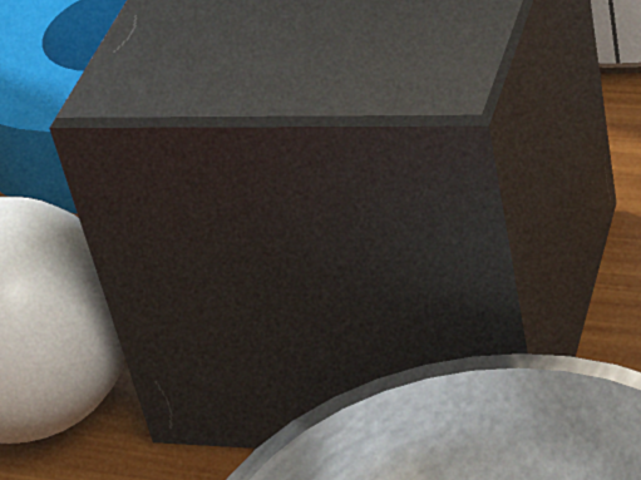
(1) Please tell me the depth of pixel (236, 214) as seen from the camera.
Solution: The depth is 30 centimetres.
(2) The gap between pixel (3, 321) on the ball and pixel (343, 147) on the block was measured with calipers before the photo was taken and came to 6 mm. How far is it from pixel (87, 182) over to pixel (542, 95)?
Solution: Estimated: 7 centimetres.
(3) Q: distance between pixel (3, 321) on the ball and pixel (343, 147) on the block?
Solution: I think there's been a mix-up: it looks like 6 centimetres, not 6 mm.
